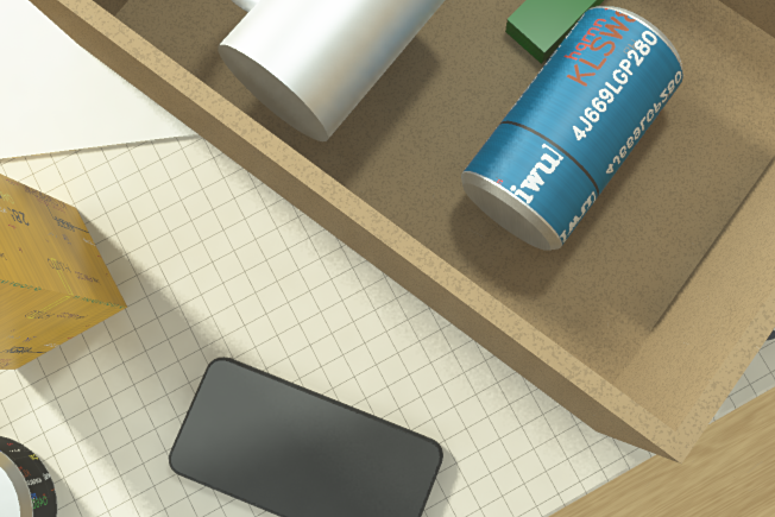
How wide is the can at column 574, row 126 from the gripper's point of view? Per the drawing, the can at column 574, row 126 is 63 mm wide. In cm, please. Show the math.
Physical size = 6.3 cm (as stated)
There's nothing to calculate: the width is 6.3 cm.
